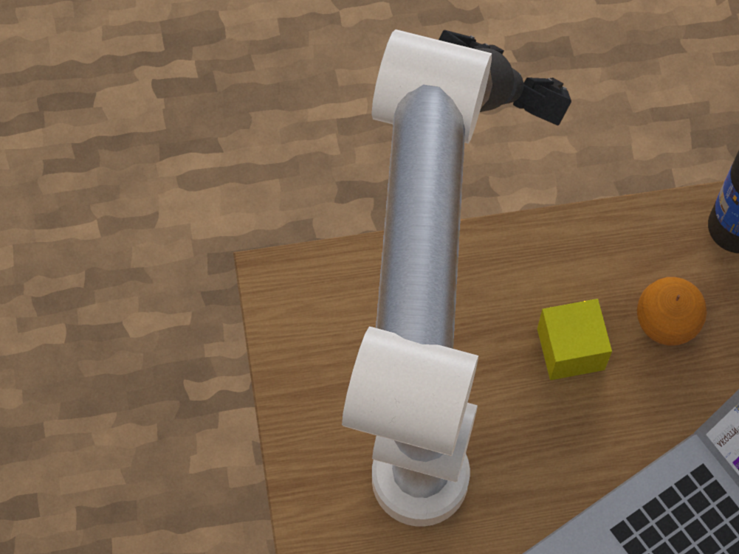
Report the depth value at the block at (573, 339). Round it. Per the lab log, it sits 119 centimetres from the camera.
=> 119 centimetres.
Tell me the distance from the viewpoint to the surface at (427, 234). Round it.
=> 87 centimetres.
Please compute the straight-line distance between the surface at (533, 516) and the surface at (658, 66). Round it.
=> 90 centimetres.
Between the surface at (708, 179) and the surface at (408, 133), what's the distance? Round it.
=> 105 centimetres.
